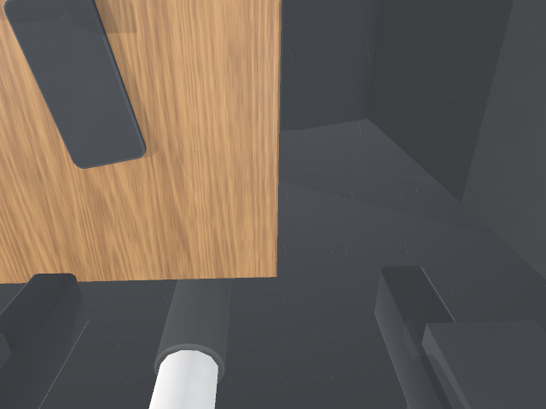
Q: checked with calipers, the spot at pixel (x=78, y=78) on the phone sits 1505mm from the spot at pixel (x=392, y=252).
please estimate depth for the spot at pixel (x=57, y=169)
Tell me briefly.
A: The camera is 436mm from the spot at pixel (x=57, y=169).
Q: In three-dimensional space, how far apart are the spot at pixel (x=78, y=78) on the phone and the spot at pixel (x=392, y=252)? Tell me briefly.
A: Straight line: 1505mm.
